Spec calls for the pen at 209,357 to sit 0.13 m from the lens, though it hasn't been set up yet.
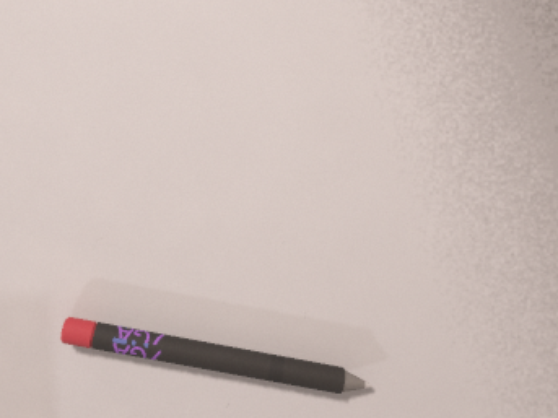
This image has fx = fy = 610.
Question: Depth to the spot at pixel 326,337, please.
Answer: Around 0.253 m.

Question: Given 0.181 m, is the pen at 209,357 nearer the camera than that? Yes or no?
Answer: no

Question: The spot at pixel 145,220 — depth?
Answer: Roughly 0.232 m from the viewpoint.

